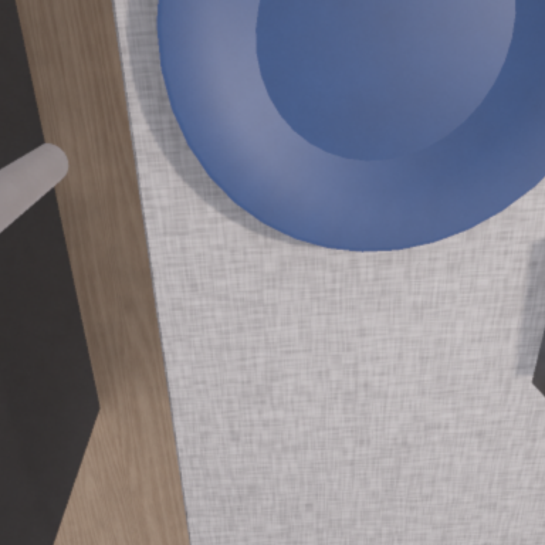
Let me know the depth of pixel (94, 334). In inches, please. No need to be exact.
52 in.
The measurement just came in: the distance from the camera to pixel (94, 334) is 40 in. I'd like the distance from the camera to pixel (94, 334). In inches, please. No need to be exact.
40 in.
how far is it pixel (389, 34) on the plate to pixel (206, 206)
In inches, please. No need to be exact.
4 in.
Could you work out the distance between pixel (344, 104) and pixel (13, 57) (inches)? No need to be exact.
28 in.
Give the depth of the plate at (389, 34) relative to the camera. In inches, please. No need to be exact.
9 in.
